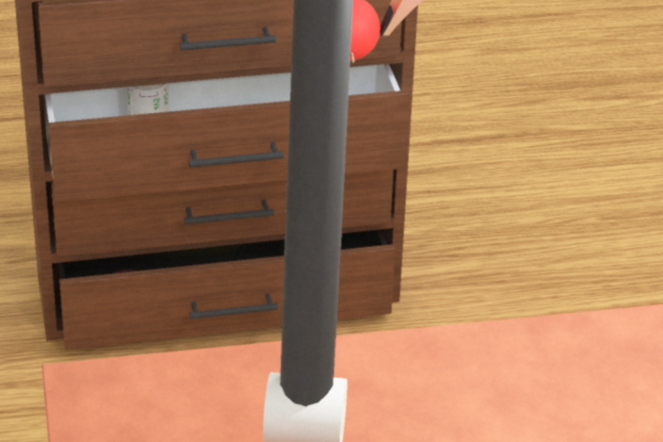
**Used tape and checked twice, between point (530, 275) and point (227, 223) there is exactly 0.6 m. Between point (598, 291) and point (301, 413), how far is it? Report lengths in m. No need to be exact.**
approximately 1.7 m

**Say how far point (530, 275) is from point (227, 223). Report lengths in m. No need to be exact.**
0.6 m

